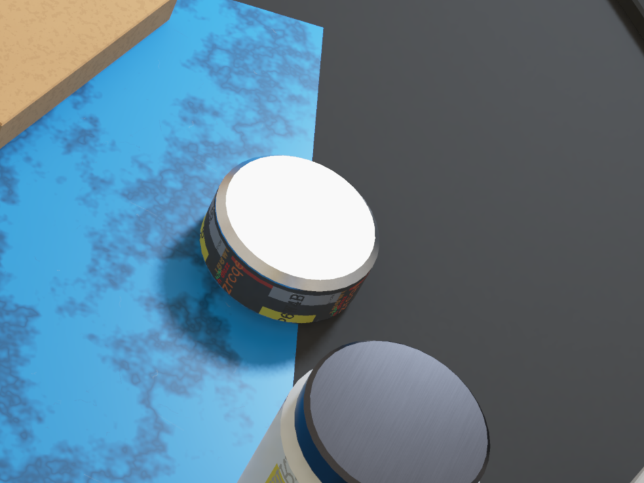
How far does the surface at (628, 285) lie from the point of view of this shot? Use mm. 1058
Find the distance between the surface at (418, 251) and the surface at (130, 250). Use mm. 158
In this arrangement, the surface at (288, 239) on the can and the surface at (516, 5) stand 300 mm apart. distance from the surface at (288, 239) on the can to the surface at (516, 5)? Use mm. 300
